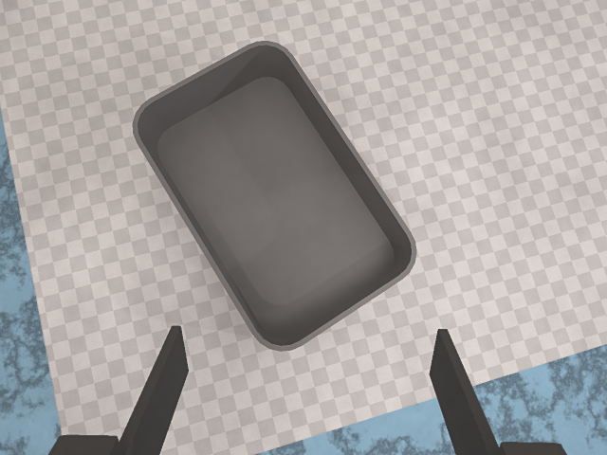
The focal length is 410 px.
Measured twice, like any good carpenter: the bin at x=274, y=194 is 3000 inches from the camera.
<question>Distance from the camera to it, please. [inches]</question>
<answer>About 15.3 inches, going by the photo. Is 3000 inches a typo?</answer>
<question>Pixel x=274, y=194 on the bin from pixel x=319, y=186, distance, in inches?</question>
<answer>1.7 inches or so.</answer>
